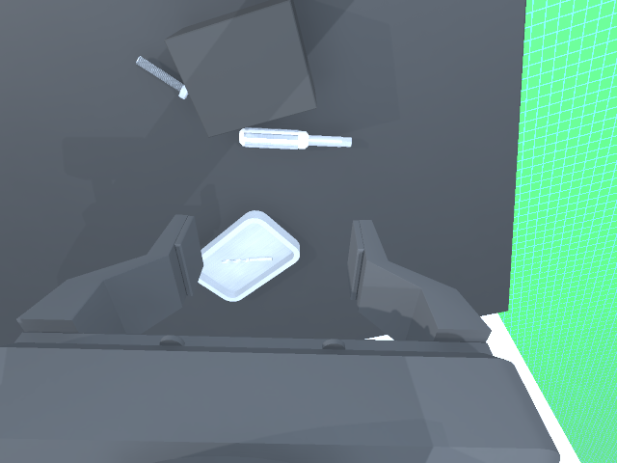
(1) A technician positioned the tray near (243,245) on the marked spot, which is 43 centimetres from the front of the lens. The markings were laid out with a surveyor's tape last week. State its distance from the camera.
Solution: 43 centimetres
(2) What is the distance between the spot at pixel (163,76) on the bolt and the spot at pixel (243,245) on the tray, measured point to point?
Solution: 19.9 centimetres
